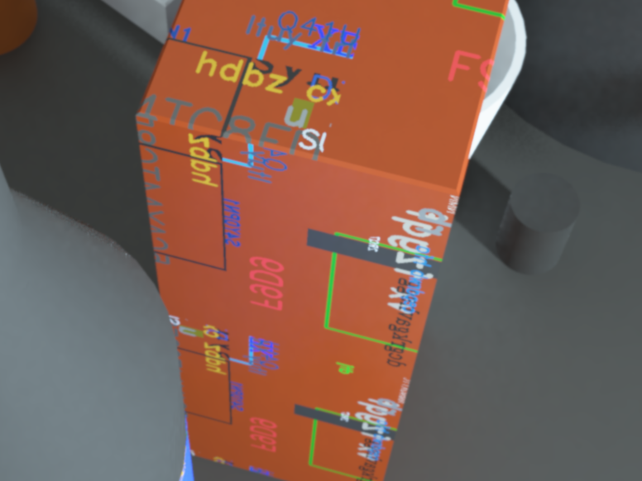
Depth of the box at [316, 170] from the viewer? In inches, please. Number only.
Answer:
10.7
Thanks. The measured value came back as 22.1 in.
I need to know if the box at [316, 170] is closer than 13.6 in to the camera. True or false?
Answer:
False.
